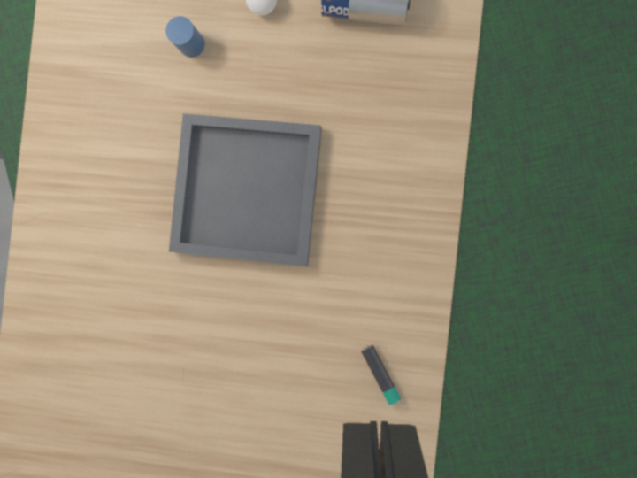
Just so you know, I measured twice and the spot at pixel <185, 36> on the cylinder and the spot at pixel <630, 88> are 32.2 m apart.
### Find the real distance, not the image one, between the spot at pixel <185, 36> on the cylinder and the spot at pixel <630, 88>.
Roughly 32.2 cm. The 32.2 m figure must have the wrong number or unit.

